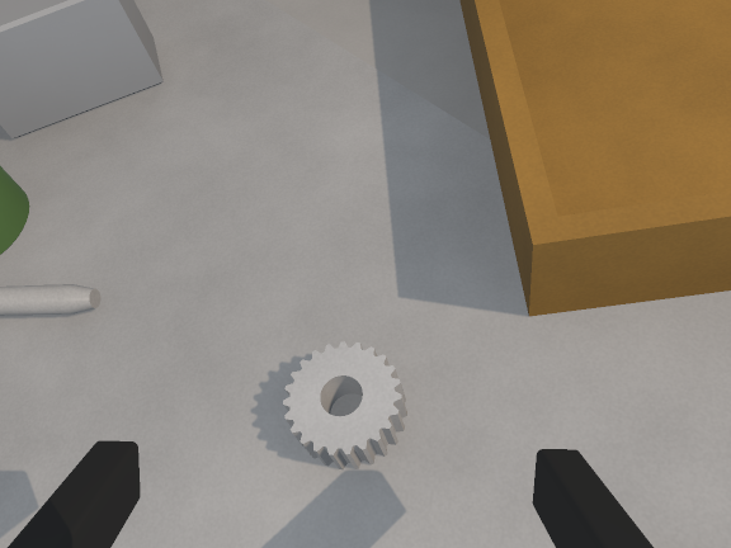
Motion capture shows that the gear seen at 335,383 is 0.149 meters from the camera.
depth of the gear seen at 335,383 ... 0.149 meters
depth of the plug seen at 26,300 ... 0.178 meters
